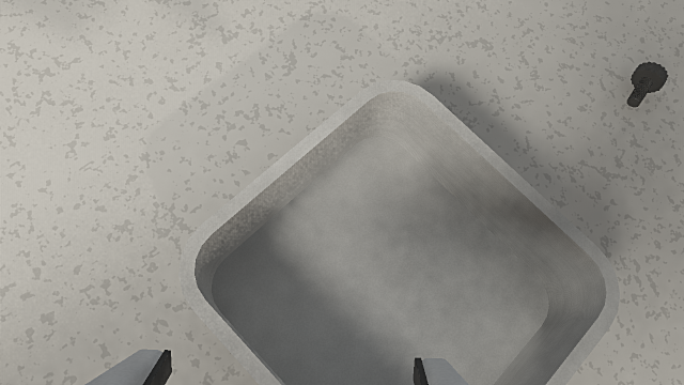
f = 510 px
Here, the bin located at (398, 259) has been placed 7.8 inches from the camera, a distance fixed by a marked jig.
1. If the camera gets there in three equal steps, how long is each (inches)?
2.6
